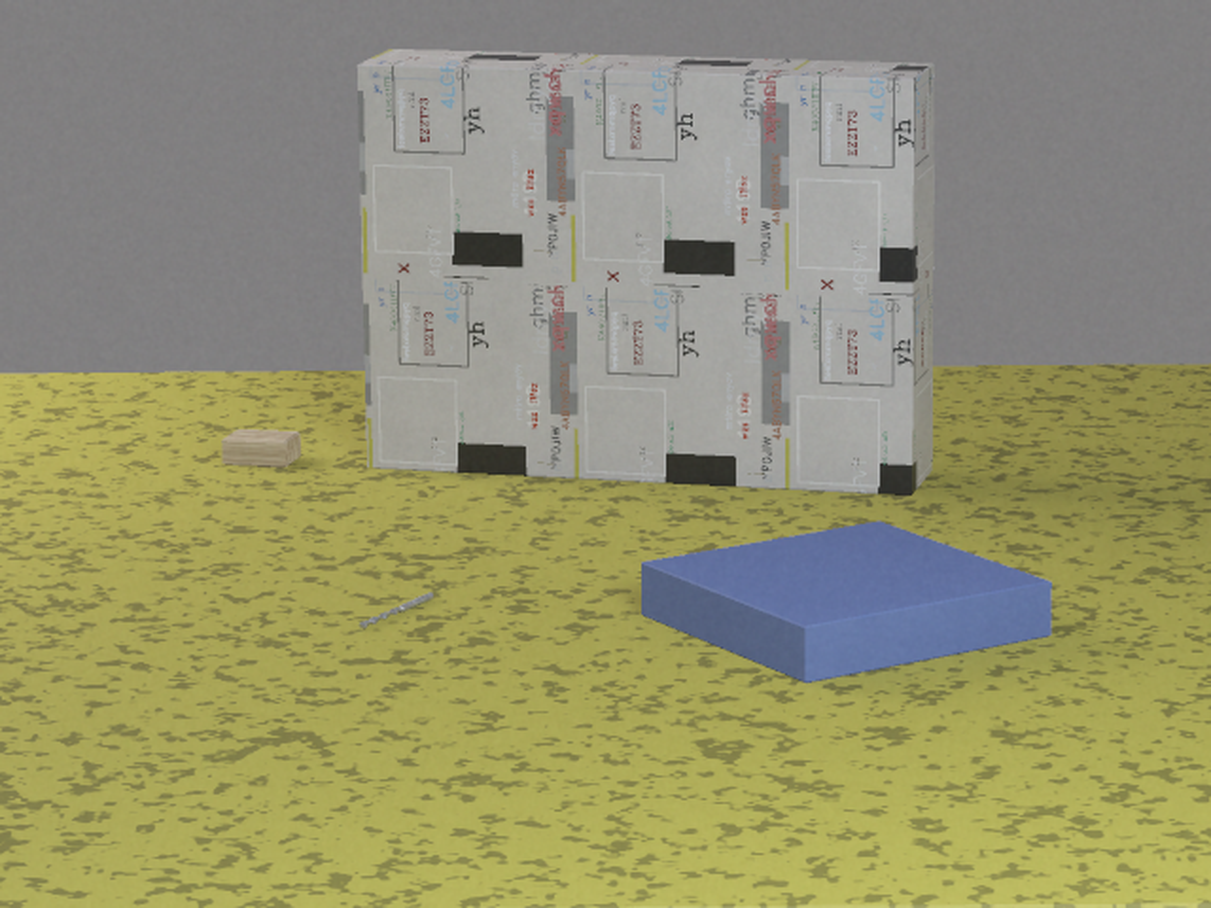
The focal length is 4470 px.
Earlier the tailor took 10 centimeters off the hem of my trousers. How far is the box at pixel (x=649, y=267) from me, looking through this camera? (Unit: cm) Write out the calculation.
Real size ≈ 28.0 cm
Opposite edges: (362, 264), (932, 279)
Size in pixels = √((932 - 362)² + (279 - 264)²) = 570 px
Distance from the camera = focal length · real size / size in pixels = 4470 · 28.0 / 570 = 219.6 cm
